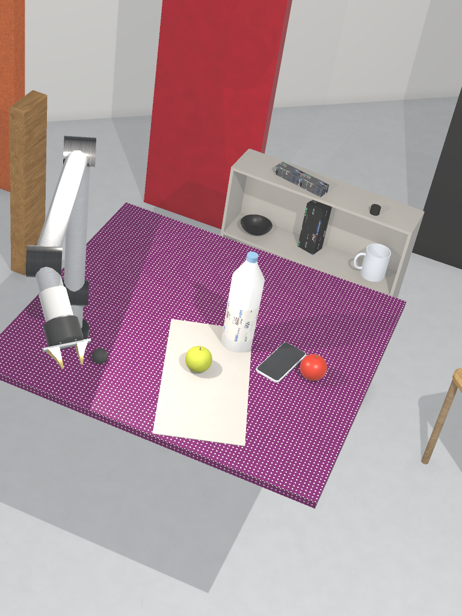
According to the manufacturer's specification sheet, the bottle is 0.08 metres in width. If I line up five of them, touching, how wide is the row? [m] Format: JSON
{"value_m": 0.4}
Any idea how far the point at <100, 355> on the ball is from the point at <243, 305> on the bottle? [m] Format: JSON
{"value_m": 0.38}
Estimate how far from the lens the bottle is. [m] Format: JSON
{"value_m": 2.47}
